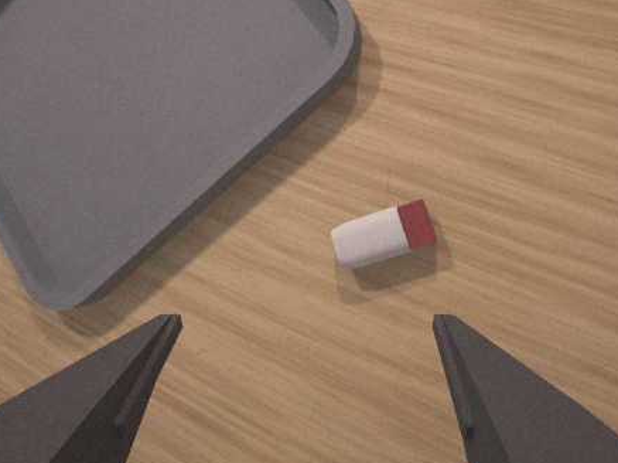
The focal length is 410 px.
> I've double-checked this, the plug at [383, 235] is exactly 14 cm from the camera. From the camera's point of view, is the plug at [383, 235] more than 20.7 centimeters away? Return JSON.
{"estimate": false}
